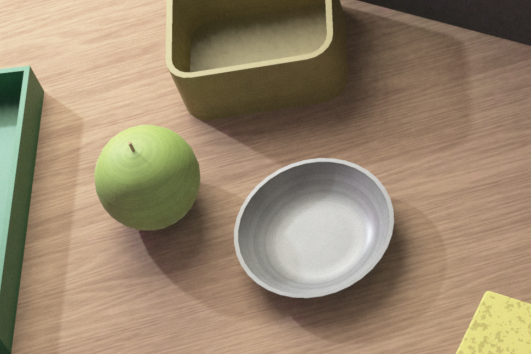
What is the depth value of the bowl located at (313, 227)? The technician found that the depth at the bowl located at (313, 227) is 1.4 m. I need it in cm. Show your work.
Depth = 140.0 cm (your figure)
There's nothing to calculate: the depth is 140.0 cm.
